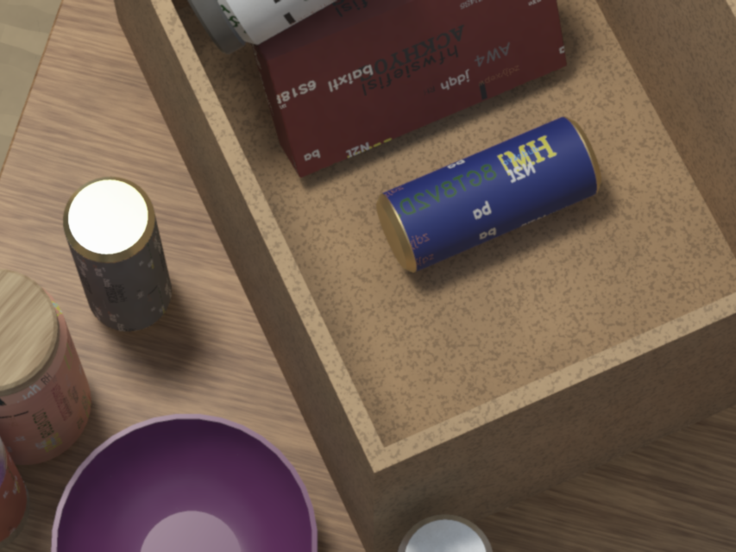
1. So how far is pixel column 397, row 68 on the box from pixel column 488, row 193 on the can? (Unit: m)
Approximately 0.1 m
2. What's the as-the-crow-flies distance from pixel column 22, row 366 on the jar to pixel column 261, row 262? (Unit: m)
Approximately 0.14 m
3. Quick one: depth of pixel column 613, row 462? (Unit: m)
Approximately 1.45 m
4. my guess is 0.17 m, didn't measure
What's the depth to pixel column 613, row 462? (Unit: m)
Approximately 1.45 m
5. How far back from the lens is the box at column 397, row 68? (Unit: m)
Approximately 1.47 m
